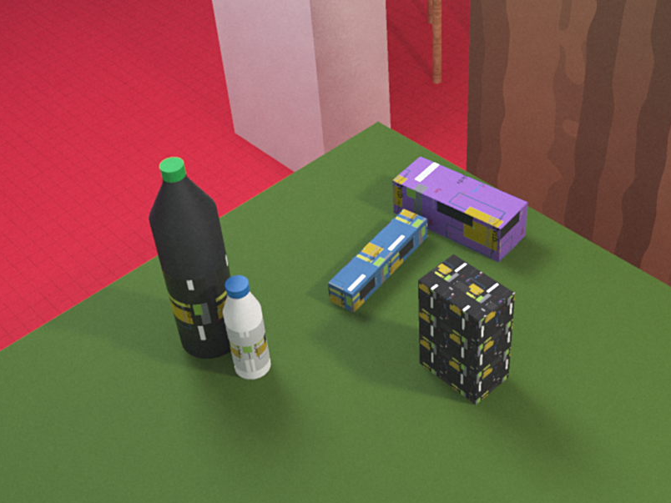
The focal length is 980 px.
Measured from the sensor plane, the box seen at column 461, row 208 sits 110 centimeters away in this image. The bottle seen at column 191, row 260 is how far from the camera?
That's 93.4 centimeters.

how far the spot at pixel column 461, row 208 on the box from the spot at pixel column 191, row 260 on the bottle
It comes to 33 centimeters.

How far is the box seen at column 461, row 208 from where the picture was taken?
That's given as 110 centimeters.

